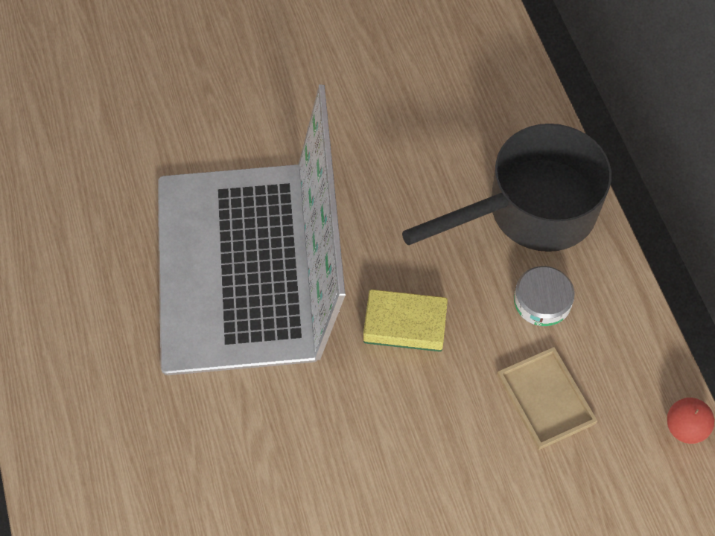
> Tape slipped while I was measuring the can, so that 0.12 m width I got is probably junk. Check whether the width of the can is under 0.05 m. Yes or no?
no
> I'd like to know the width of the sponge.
0.08 m
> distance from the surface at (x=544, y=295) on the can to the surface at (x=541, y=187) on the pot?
0.2 m
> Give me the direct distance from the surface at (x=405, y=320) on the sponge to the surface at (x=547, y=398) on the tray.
0.23 m
